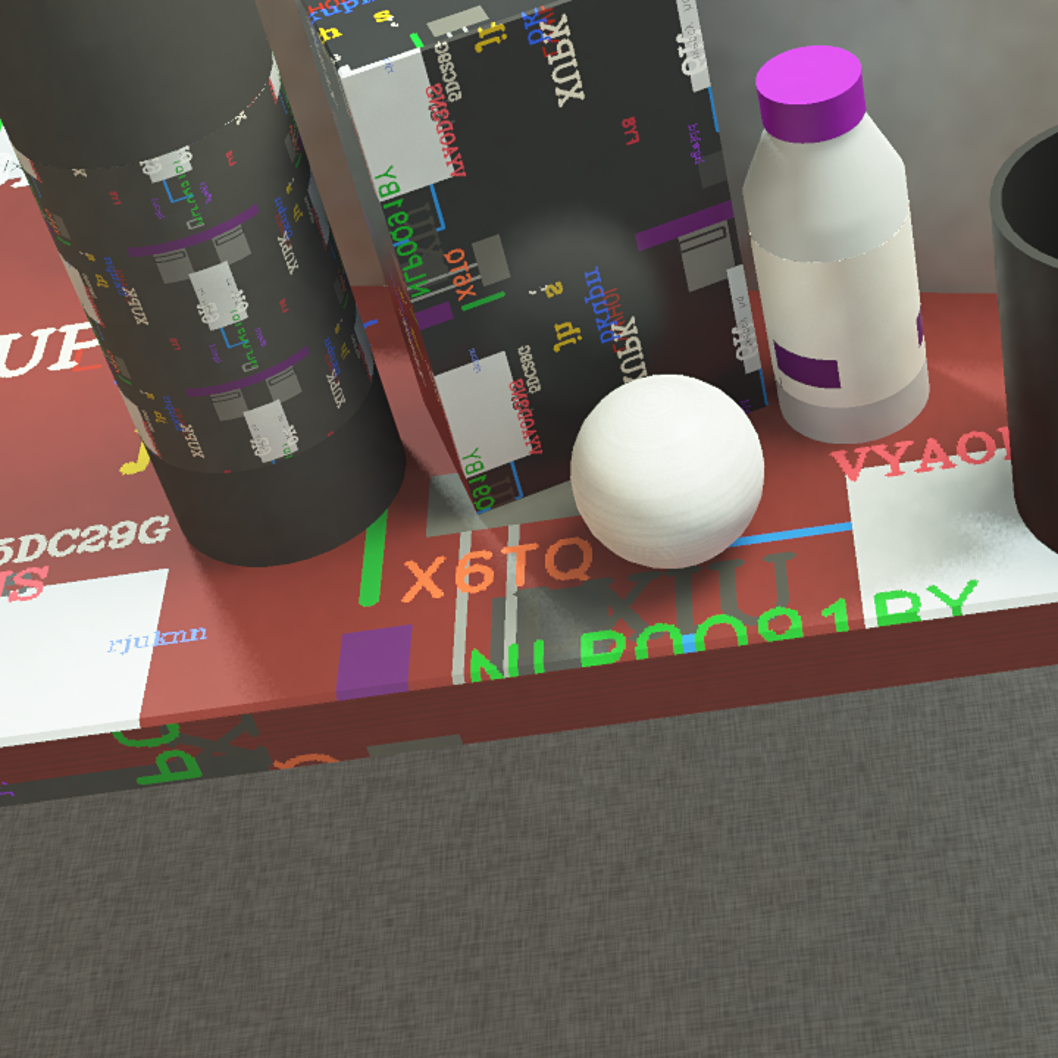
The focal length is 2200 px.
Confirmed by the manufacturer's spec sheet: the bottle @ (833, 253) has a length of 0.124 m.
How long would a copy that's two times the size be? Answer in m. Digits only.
0.248
